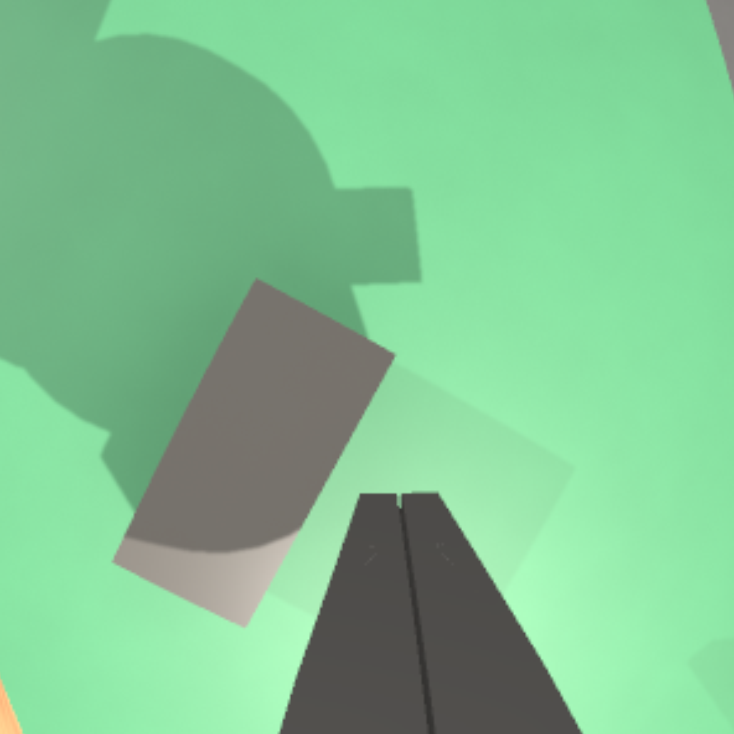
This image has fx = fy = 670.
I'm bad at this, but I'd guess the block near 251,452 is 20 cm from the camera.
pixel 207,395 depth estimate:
14.4 cm
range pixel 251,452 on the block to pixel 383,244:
7.2 cm
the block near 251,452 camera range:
14.6 cm
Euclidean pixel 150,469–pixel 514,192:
13.2 cm
